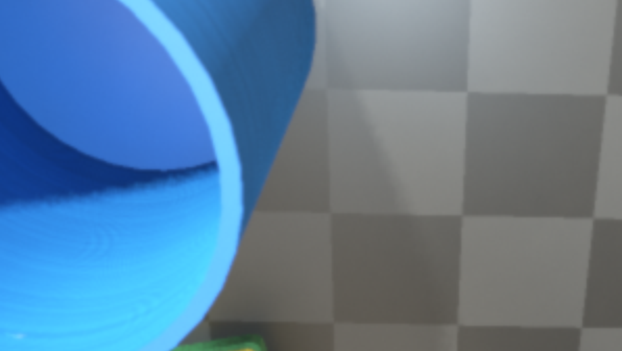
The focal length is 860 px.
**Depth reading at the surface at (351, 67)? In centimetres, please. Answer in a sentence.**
The distance between the lens and the surface at (351, 67) is 21.4 centimeters.

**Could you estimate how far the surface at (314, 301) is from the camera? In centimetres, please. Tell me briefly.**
The depth at the surface at (314, 301) is 24.5 centimeters.

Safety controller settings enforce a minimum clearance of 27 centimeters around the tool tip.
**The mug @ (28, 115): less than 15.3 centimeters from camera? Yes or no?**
no

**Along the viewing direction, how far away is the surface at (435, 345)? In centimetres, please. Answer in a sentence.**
In camera coordinates, the surface at (435, 345) has a depth of 24.7 centimeters.

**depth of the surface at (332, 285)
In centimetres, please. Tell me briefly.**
The depth at the surface at (332, 285) is 24.2 centimeters.

